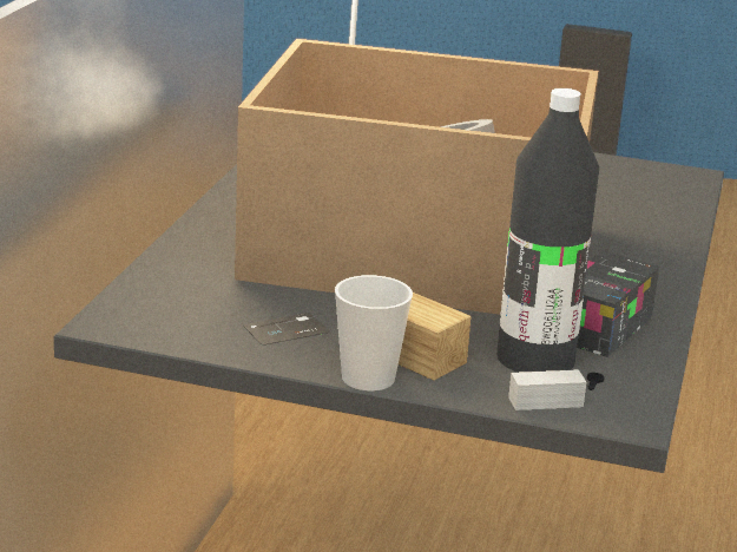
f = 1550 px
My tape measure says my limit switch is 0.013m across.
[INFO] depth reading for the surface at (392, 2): 4.3m.
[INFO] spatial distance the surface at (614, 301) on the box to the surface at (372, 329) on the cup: 0.3m.
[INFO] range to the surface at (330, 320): 1.8m.
